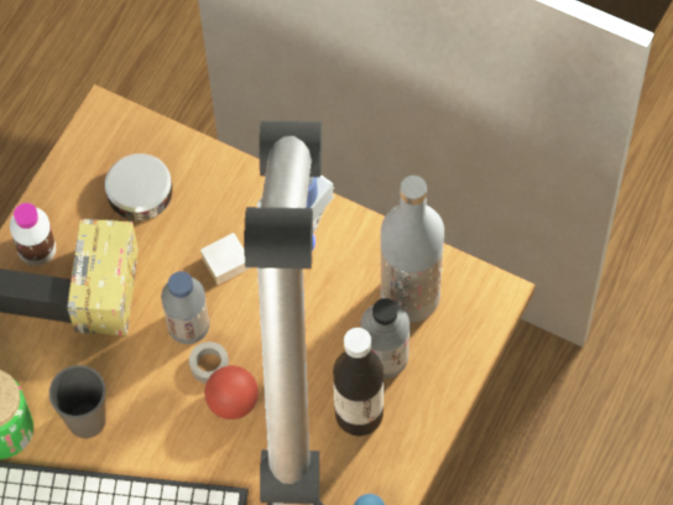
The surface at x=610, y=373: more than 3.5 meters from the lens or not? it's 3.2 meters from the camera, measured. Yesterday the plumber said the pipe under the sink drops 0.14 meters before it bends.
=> no
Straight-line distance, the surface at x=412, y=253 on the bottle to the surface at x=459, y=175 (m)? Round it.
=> 0.6 meters
